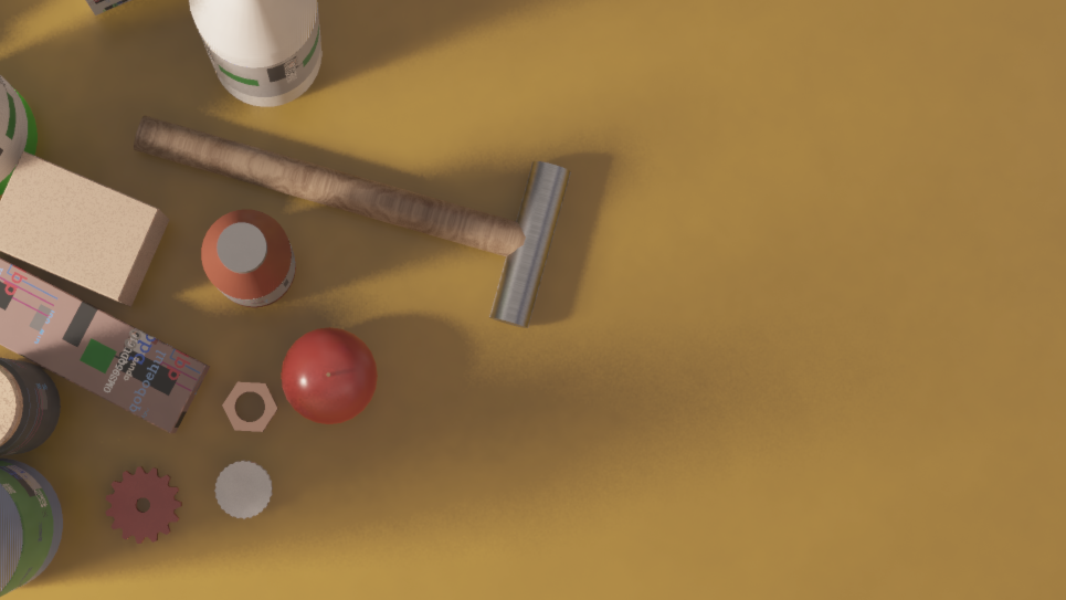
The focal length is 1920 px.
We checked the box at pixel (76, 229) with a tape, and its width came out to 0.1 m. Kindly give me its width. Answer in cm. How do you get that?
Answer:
Real size = 10.0 cm (as stated)
No estimate is needed, so the answer is 10.0 cm.
